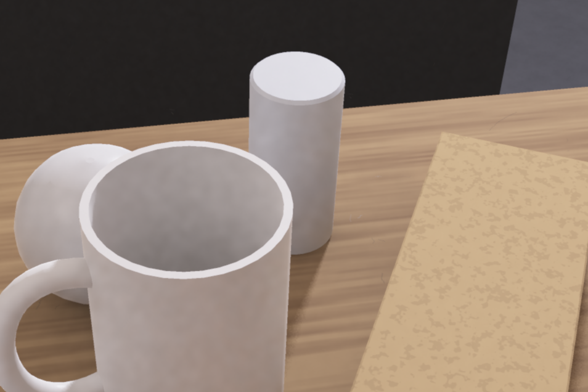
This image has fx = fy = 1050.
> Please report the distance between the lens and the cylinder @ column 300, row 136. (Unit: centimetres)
Approximately 43.1 cm
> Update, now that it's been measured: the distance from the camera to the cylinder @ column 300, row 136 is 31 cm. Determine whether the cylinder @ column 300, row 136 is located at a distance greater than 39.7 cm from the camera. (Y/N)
N
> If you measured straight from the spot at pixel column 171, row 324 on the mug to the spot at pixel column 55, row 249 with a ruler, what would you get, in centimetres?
Approximately 6.8 cm
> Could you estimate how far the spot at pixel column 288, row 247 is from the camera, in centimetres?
Approximately 24.8 cm
